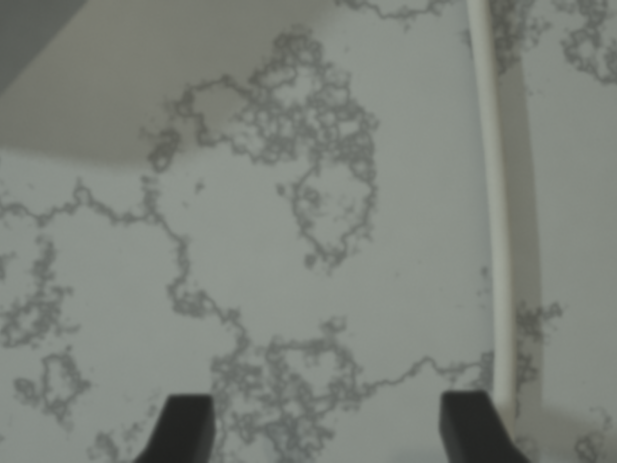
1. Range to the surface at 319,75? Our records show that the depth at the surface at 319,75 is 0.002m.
Roughly 0.137m. The 0.002m figure must have the wrong number or unit.
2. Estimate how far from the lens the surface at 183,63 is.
0.136m
